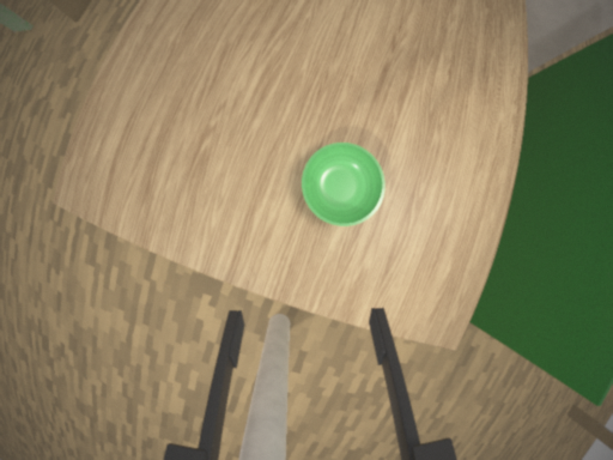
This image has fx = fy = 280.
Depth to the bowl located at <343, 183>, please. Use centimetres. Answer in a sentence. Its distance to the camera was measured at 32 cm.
It's 32 cm, as stated.
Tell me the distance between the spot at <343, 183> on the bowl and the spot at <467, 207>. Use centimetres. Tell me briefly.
Straight line: 17.4 cm.
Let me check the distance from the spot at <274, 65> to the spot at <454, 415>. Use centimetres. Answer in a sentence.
It comes to 183.3 cm.
